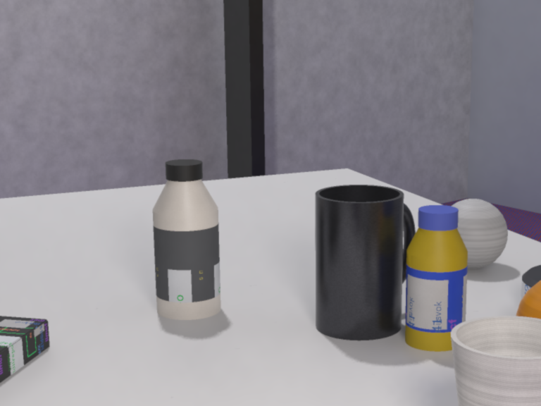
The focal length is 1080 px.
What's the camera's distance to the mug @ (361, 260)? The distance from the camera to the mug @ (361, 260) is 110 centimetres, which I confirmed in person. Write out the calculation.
Depth ≈ 110.0 cm (your figure)
Answer: 110.0 cm
